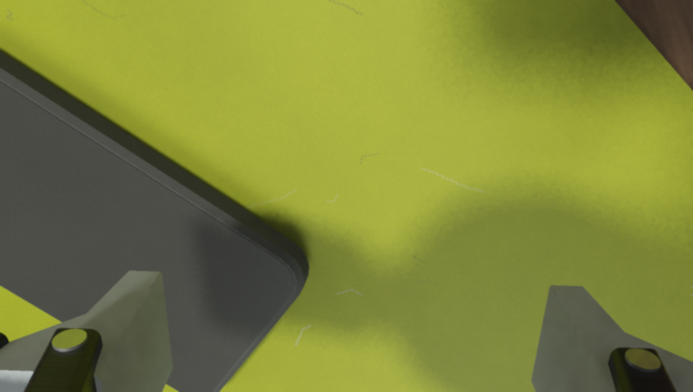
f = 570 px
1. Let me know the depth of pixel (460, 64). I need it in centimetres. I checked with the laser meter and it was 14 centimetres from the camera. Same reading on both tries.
14 centimetres
